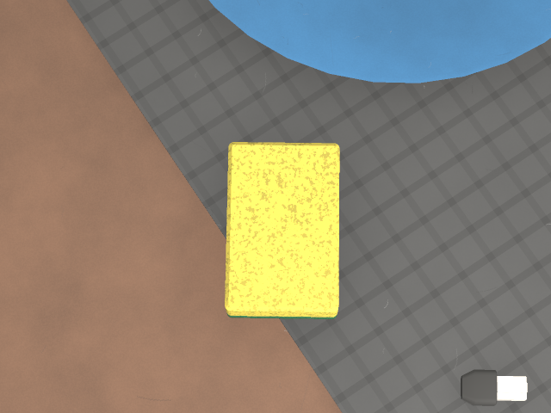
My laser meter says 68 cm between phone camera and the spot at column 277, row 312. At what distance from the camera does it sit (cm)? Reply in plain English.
The depth is 68 cm.

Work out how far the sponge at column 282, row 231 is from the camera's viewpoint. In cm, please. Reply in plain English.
It's 68 cm away.

